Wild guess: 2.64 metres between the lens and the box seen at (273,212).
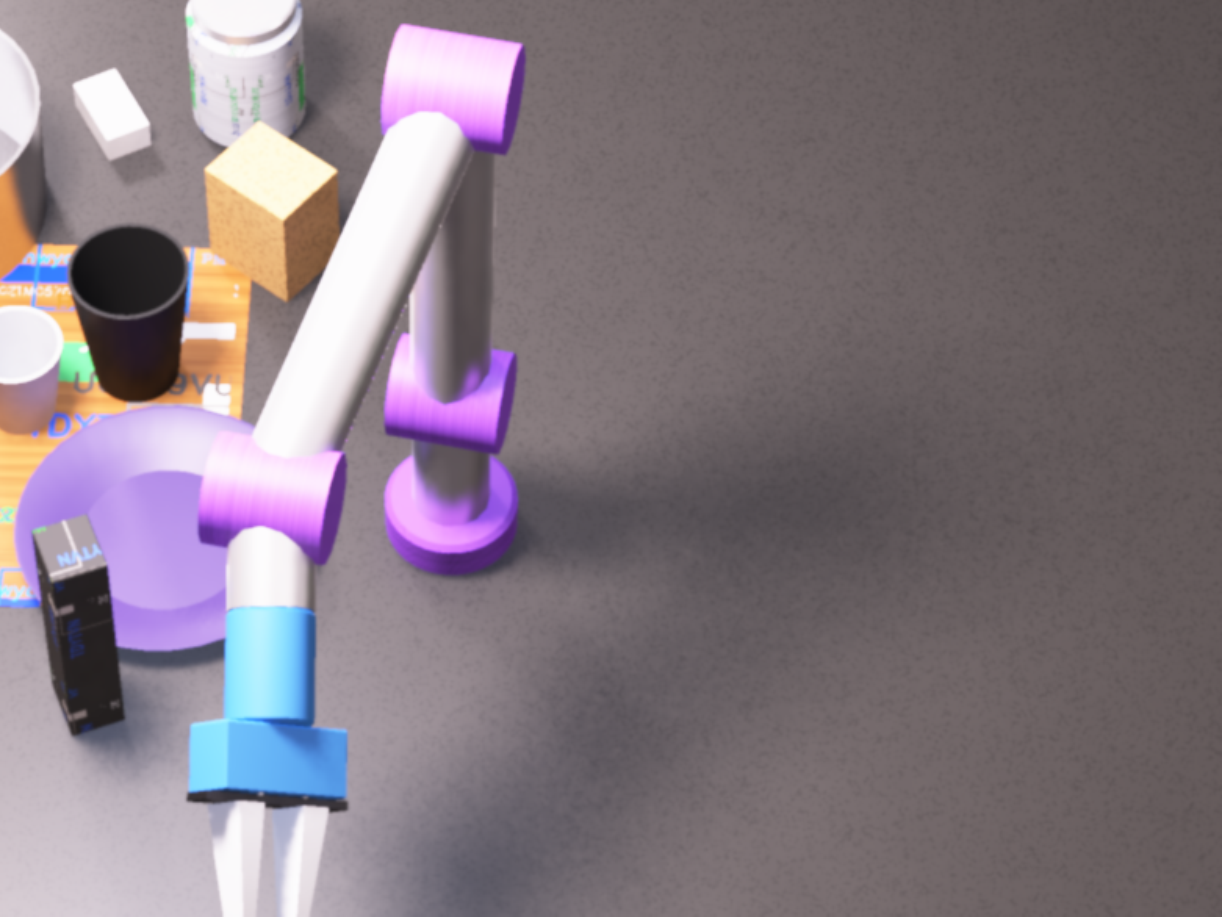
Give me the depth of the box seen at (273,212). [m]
3.03 metres.
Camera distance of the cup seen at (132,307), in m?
3.05 metres.
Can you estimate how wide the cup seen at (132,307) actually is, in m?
0.07 metres.
